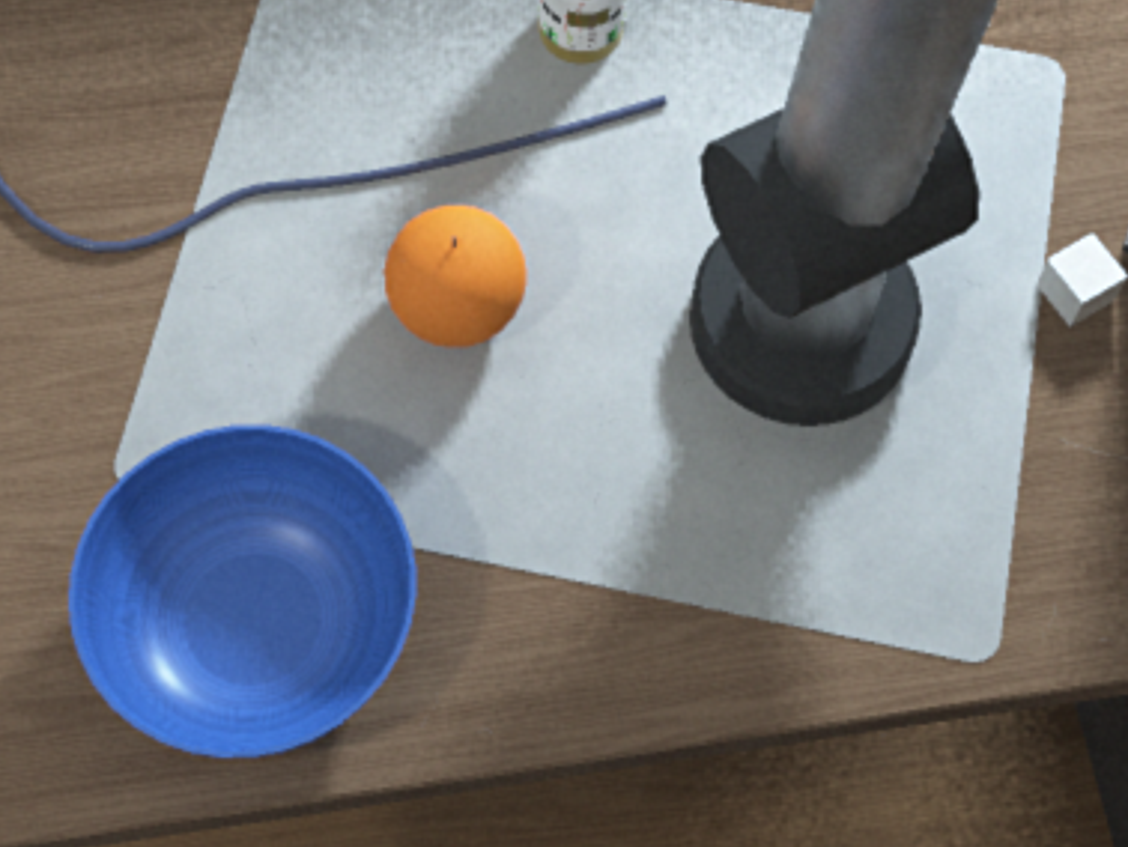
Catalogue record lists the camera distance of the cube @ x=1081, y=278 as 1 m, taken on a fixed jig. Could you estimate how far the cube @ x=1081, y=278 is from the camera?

1 m

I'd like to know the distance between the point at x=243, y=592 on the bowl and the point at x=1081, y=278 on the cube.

about 0.4 m

